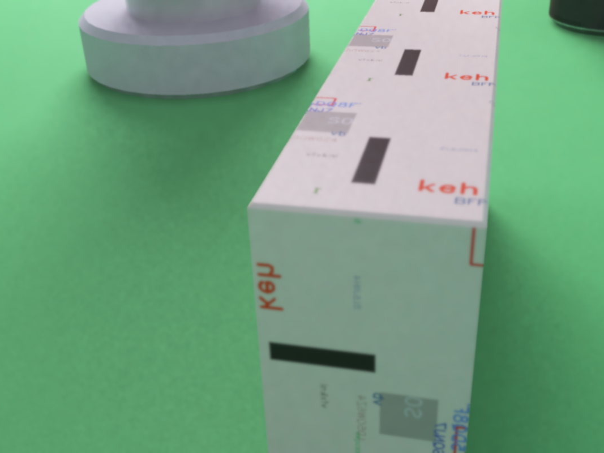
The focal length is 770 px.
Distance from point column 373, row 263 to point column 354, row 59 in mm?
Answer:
80
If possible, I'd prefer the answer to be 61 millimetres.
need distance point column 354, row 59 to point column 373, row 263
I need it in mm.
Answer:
80
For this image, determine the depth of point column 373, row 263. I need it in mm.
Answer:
130
